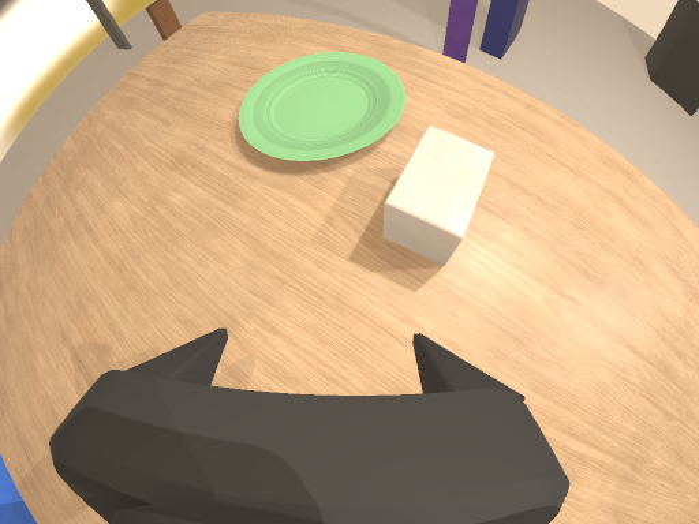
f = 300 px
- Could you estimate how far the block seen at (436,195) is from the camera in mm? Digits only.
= 185
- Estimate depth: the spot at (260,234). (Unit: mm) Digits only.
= 250
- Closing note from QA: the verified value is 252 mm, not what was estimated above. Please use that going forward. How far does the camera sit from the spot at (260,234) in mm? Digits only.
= 252
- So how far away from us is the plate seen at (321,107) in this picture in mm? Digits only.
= 290
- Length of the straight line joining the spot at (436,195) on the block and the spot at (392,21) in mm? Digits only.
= 1977
